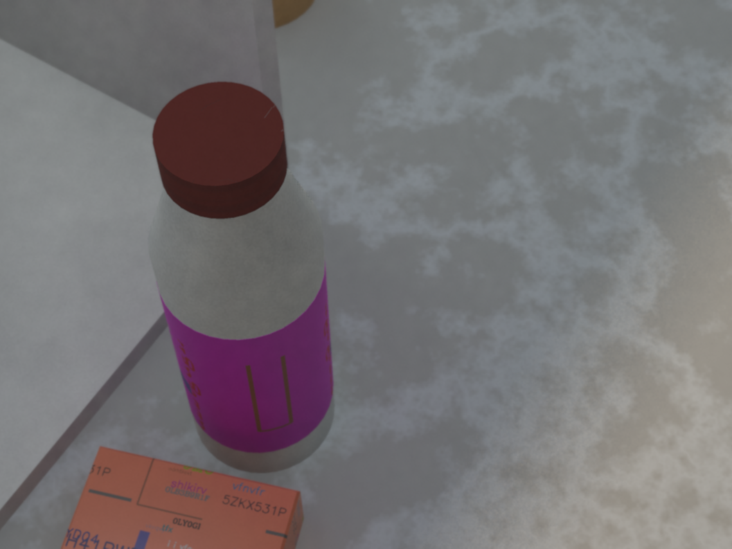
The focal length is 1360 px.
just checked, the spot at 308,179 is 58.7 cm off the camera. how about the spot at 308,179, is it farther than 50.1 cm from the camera Yes
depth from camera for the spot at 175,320 43.3 cm
